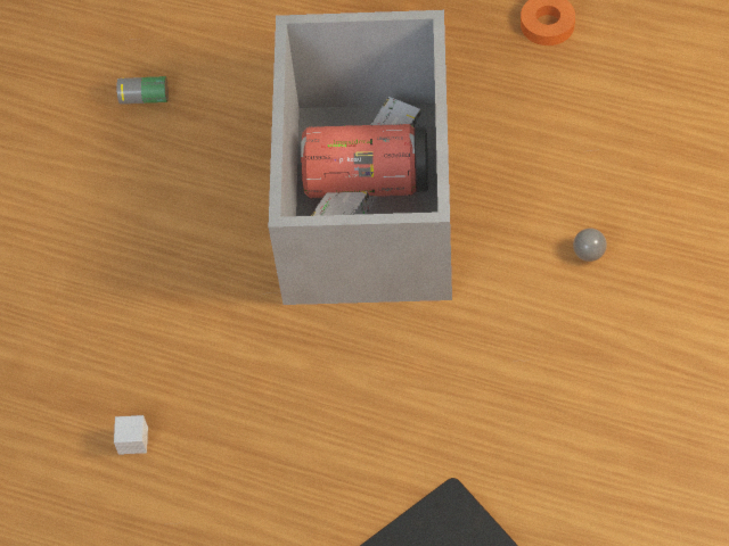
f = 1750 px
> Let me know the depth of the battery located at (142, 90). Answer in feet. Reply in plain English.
Roughly 7.3ft.
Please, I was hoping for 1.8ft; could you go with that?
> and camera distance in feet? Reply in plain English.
About 7.3ft.
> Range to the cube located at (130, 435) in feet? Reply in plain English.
About 6.4ft.
